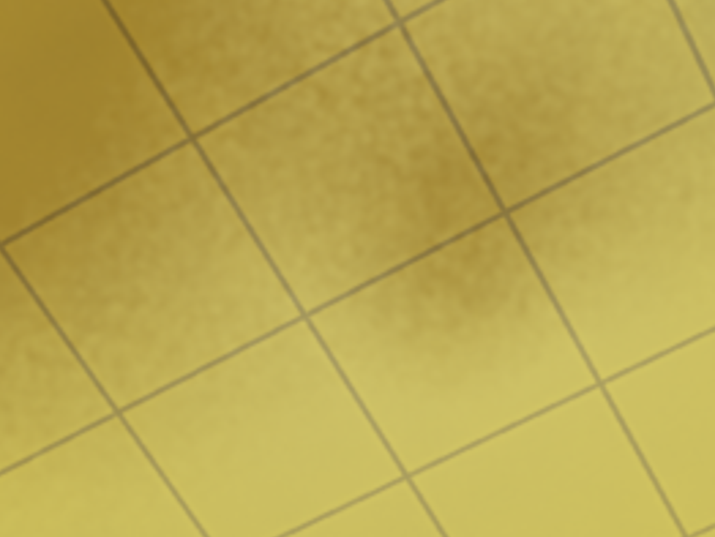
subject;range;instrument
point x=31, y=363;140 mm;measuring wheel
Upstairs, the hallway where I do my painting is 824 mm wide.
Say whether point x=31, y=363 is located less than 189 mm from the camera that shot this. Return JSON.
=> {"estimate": true}
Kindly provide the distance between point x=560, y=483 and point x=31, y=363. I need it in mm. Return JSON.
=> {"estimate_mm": 46}
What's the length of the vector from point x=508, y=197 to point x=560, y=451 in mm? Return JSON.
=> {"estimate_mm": 24}
